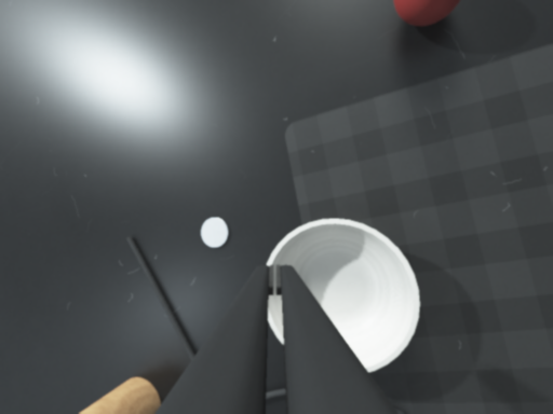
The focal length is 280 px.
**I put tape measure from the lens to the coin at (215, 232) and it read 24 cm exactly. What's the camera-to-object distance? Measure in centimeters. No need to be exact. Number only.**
24

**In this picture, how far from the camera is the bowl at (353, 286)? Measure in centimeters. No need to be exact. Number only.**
20

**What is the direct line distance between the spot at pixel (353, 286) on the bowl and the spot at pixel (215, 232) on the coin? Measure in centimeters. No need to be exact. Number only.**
12

